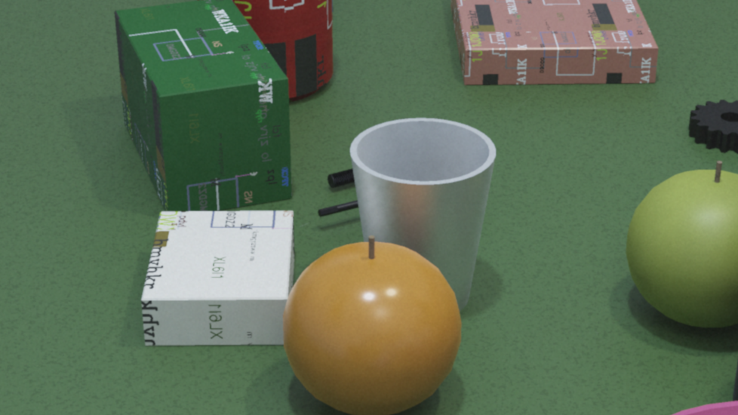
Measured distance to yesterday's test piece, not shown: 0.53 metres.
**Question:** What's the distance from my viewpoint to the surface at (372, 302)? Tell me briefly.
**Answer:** 0.635 metres or so.

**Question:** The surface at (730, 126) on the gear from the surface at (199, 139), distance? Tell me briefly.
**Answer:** ~0.309 metres

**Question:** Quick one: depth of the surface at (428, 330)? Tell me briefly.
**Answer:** About 0.64 metres.

